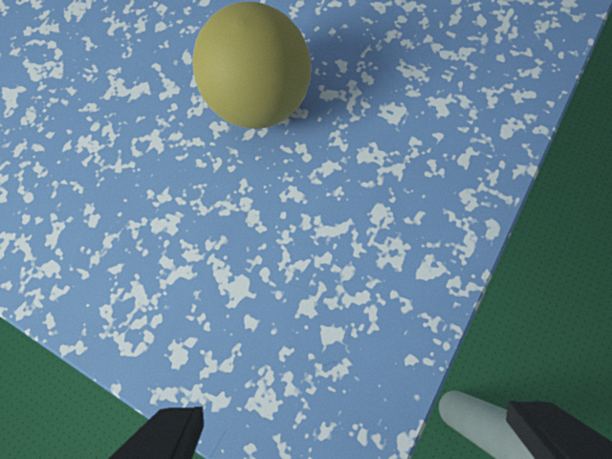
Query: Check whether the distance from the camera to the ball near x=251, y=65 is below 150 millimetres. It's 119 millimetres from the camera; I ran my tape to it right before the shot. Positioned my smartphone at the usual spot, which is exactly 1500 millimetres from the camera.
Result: Yes.
